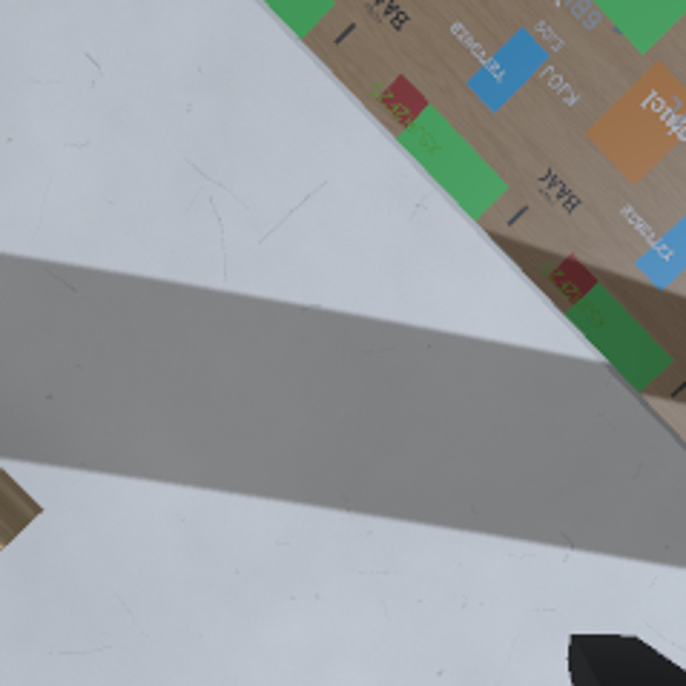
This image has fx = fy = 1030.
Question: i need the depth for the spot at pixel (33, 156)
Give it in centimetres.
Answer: 30.9 cm

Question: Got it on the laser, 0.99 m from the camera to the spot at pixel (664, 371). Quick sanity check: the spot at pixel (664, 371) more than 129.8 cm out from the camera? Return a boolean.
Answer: false

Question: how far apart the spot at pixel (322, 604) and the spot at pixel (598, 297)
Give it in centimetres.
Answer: 71.6 cm

